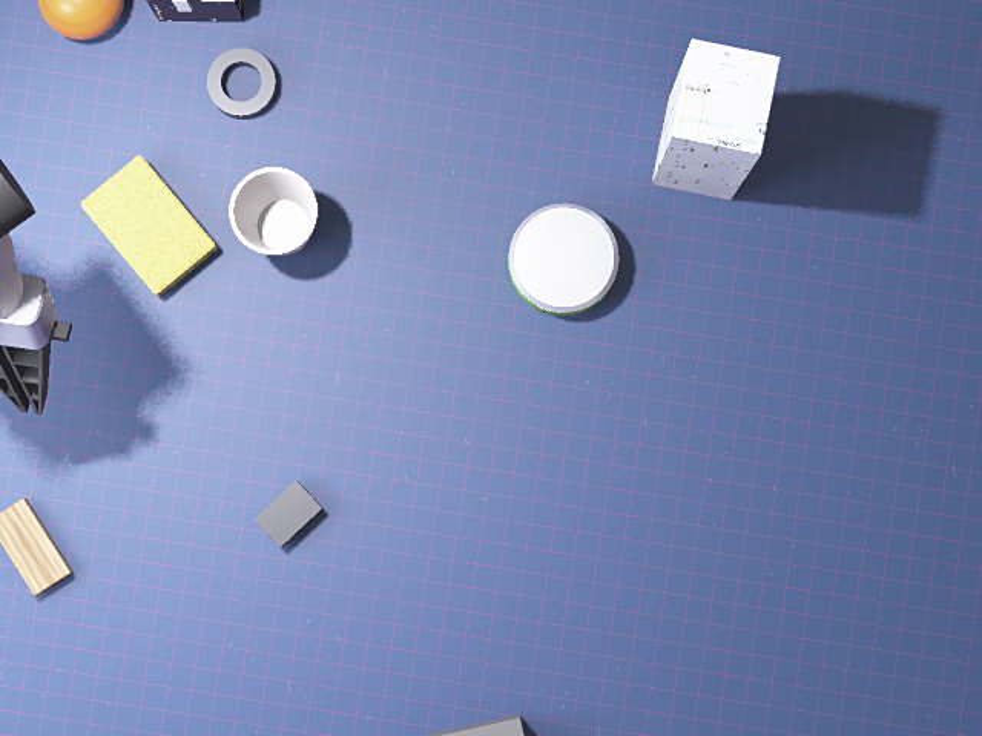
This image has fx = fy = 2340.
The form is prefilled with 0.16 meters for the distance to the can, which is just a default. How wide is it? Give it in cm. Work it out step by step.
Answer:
Depth ≈ 180.5 cm
Endpoints: (508, 259), (617, 259)
Size in pixels = 617 - 508 = 109 px
Real size = depth · size in pixels / focal length = 180.5 · 109 / 2340 = 8.4 cm
